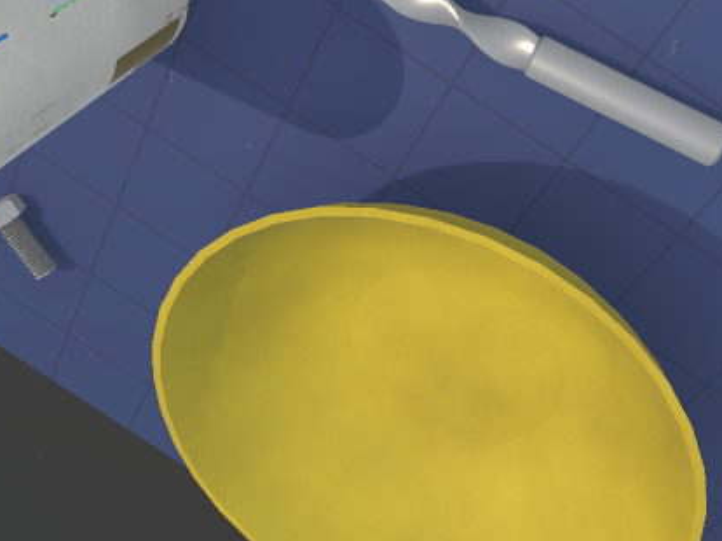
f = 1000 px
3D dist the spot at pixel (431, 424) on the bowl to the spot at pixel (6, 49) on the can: 8.3 inches.
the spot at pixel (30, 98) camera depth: 10.2 inches.
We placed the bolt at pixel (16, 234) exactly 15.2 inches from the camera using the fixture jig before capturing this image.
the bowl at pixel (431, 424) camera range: 14.5 inches.
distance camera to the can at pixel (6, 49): 9.4 inches.
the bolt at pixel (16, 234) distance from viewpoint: 15.2 inches.
